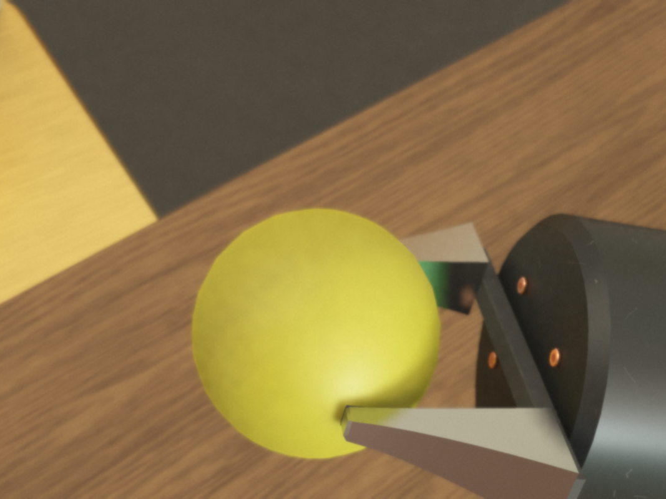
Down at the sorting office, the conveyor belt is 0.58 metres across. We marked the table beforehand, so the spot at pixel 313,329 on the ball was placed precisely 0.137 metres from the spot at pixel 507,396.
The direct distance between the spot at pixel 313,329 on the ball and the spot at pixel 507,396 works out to 0.137 metres.
